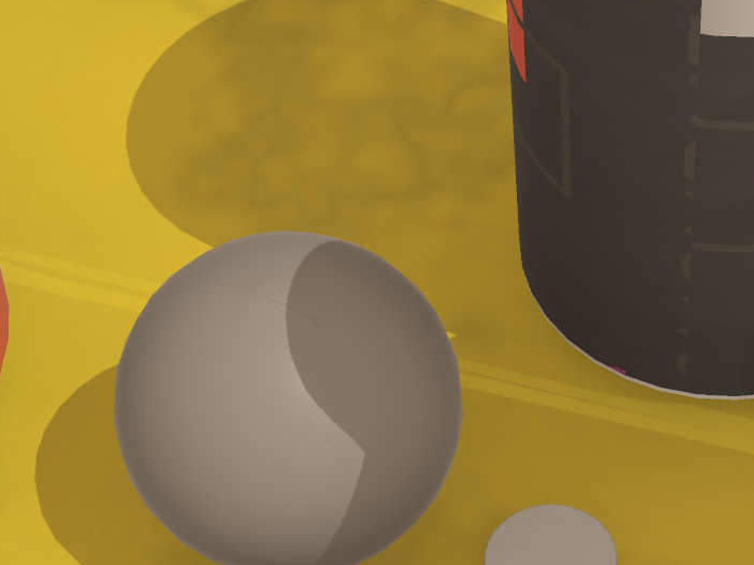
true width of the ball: 1.9 inches
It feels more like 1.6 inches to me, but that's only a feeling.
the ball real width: 1.9 inches
